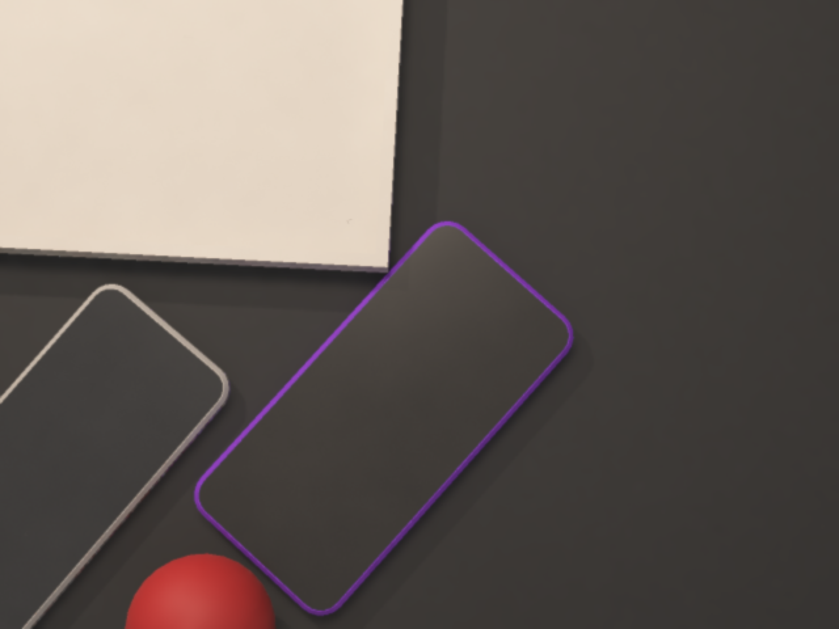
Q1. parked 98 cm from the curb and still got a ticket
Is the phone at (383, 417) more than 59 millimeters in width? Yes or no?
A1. yes

